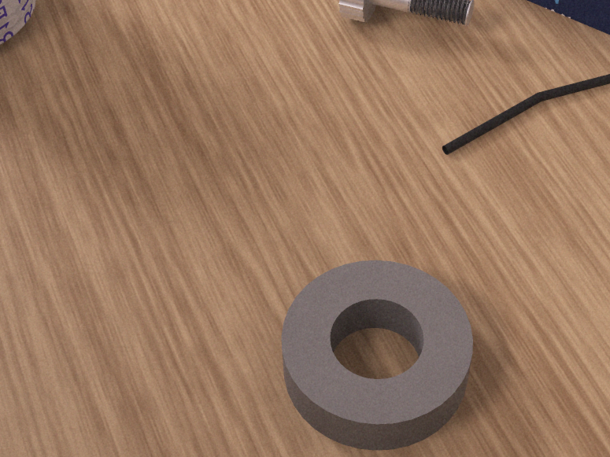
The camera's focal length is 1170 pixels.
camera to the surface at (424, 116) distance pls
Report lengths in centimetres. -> around 48.7 centimetres
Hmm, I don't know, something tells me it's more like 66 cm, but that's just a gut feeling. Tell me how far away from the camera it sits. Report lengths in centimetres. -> around 48.7 centimetres
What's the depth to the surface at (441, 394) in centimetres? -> around 38.7 centimetres
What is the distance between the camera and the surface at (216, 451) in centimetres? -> around 39.8 centimetres
